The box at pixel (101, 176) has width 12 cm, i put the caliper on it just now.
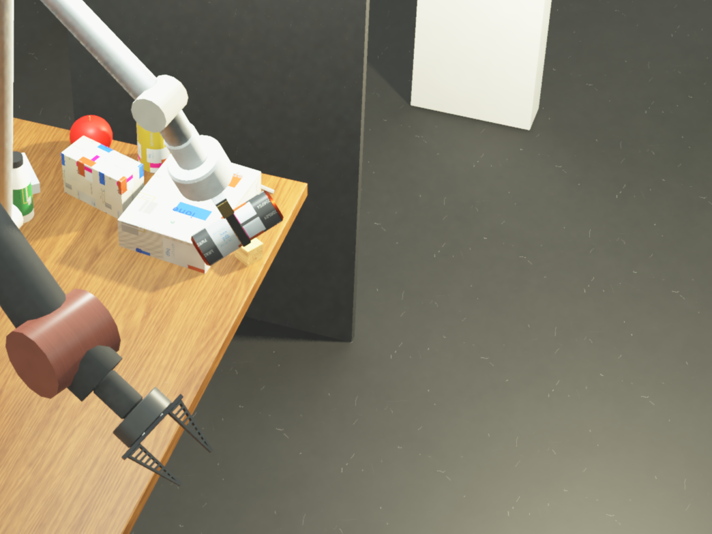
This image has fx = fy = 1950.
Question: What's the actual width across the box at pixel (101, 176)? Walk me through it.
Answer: Actual size ≈ 12.0 cm (your figure)
No estimate is needed, so the answer is 12.0 cm.
